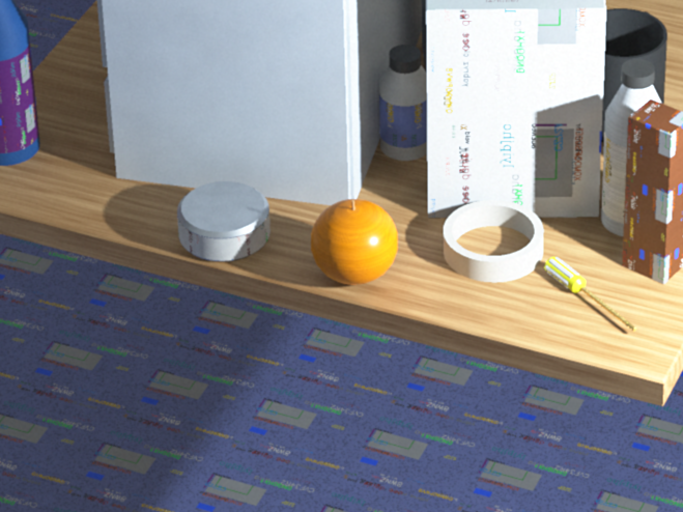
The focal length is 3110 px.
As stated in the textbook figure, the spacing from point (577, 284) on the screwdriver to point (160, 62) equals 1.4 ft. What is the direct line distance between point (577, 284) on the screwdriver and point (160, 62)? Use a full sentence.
The vector from point (577, 284) on the screwdriver to point (160, 62) has a length of 1.4 ft.
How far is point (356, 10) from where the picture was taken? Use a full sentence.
In camera coordinates, point (356, 10) has a depth of 9 ft.
